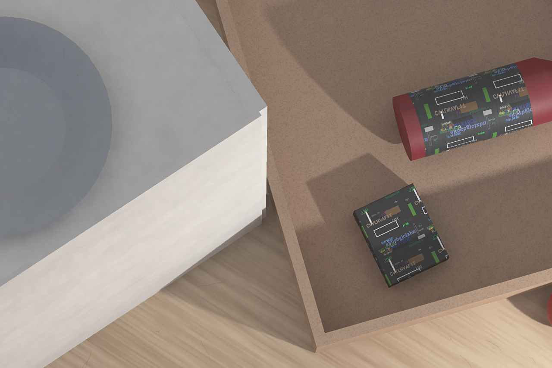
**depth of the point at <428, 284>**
2.2 metres

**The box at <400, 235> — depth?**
2.18 metres

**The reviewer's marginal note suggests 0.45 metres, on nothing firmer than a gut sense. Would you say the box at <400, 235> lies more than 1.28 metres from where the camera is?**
yes

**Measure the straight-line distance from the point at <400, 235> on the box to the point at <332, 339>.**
0.14 metres

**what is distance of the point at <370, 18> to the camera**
2.24 metres

